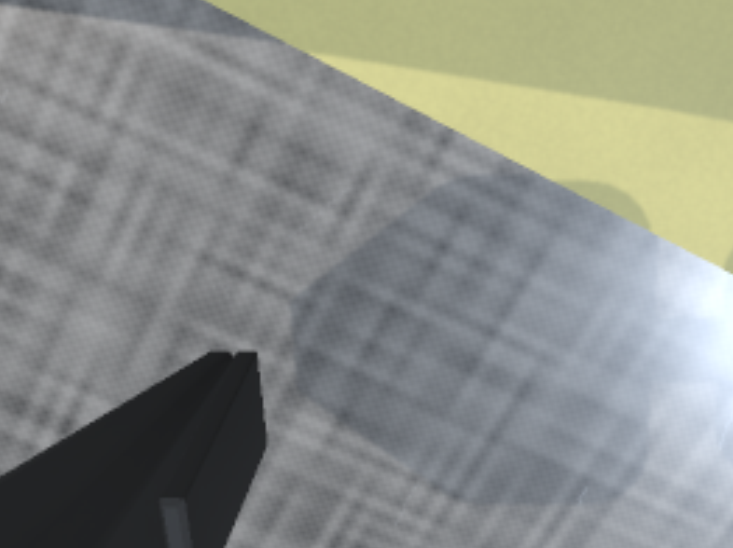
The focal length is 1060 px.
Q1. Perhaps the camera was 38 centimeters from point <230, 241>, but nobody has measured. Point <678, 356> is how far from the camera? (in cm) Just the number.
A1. 11.9

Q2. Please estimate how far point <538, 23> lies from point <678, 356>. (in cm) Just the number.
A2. 4.3

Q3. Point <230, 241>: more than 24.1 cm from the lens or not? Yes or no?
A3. No.

